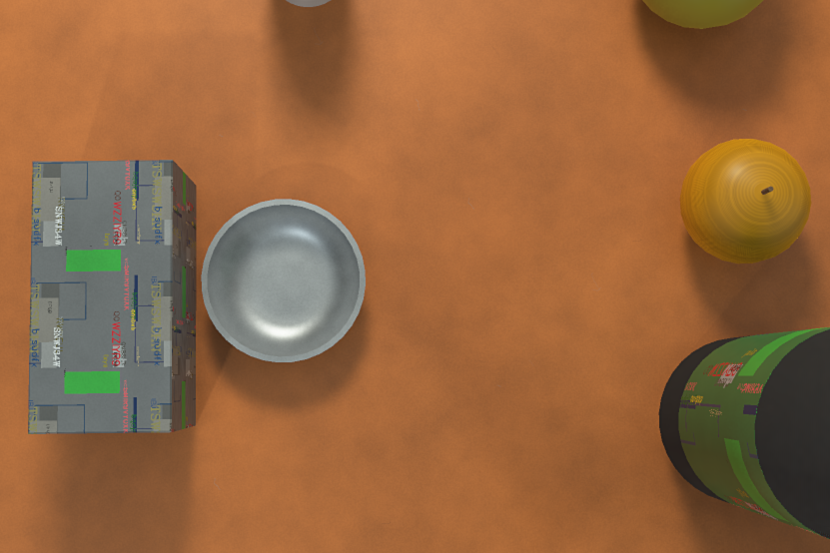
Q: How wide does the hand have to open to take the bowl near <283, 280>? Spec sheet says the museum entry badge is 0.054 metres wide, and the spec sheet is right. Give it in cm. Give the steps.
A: Distance ≈ 60.2 cm
Opposite edges: (202, 280), (365, 280)
Size in pixels = 365 − 202 = 163 px
Focal length ≈ 1150 px
Real size = distance × size in pixels ÷ focal length = 60.2 × 163 ÷ 1150 = 8.5 cm
